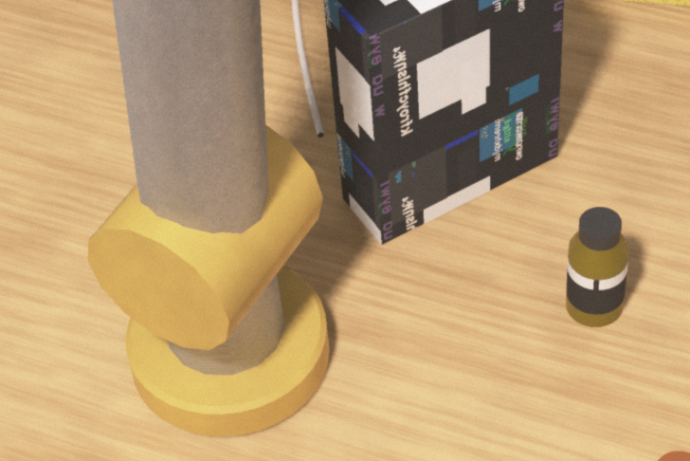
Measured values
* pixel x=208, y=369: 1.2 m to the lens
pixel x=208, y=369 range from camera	1.2 m
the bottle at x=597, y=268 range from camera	1.206 m
